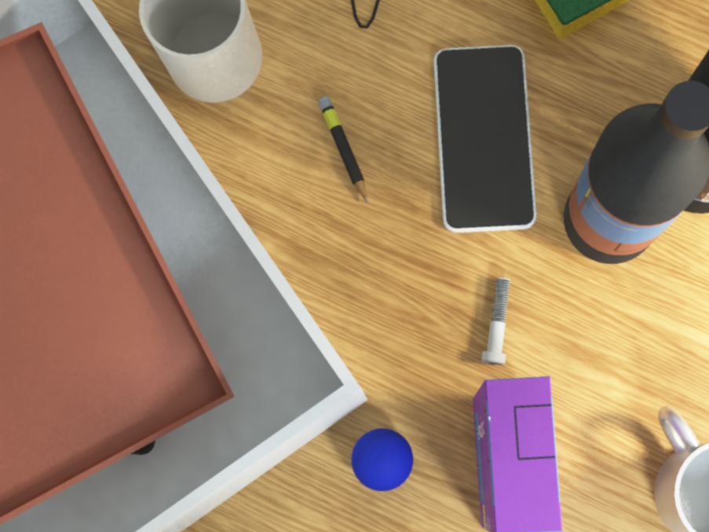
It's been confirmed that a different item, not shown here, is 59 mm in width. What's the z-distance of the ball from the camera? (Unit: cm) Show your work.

Real size ≈ 4.6 cm
Endpoints: (351, 459), (412, 459)
Apparent size = 412 - 351 = 61 px
Focal length ≈ 1230 px
Depth = focal length * real size / apparent size = 1230 * 4.6 / 61 = 92.8 cm
